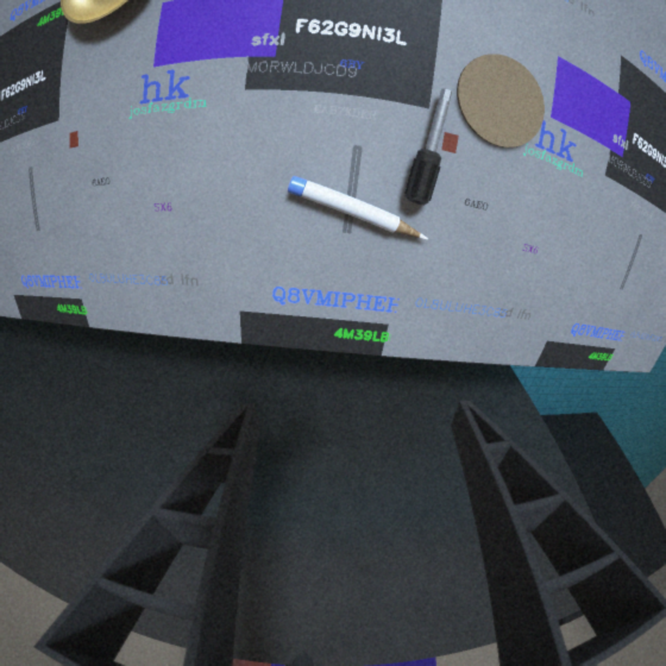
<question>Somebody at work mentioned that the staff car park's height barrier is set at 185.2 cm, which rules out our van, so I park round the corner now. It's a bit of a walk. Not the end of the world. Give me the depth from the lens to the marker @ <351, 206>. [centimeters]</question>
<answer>Estimated at 24.4 centimetres.</answer>
